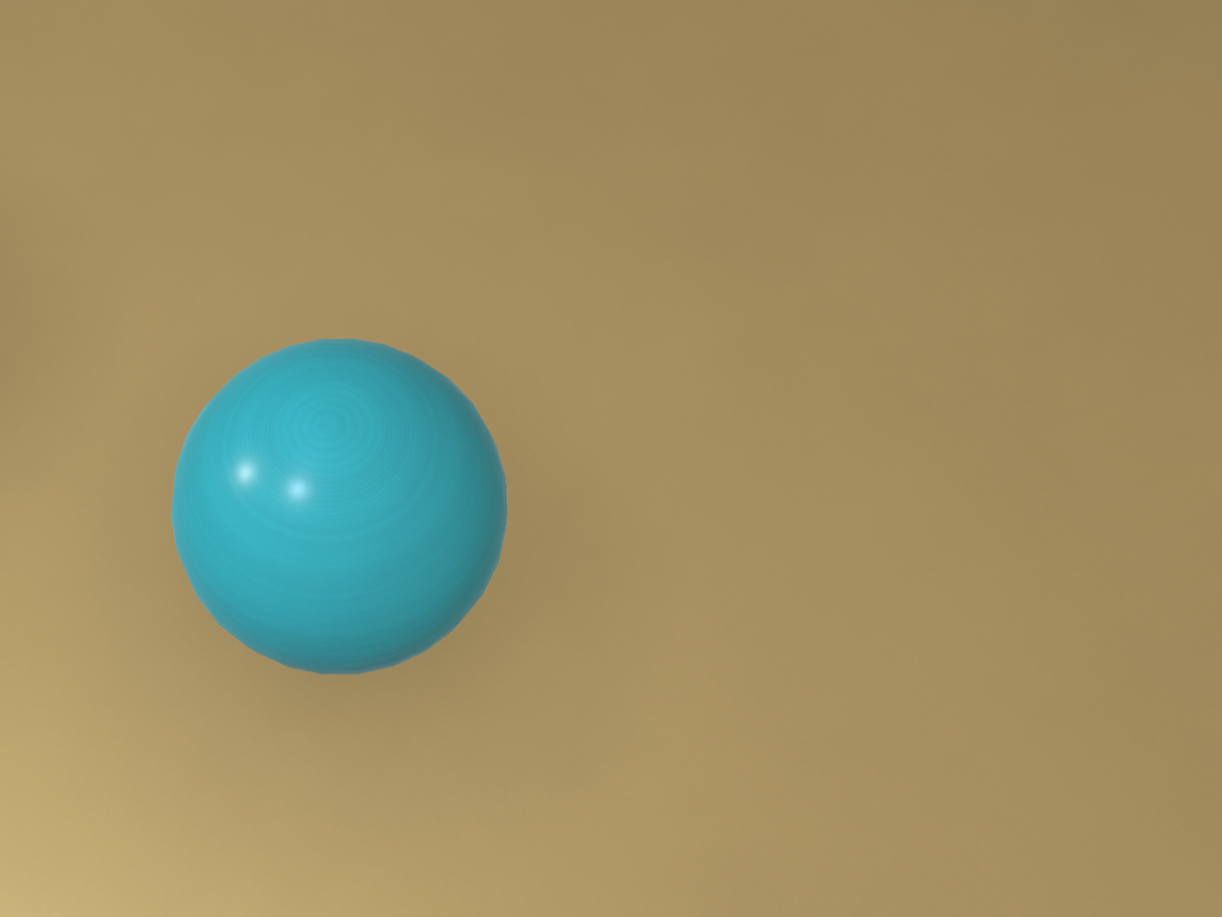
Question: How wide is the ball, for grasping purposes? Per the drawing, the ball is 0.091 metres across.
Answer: In reality, the ball is 0.091 metres wide.

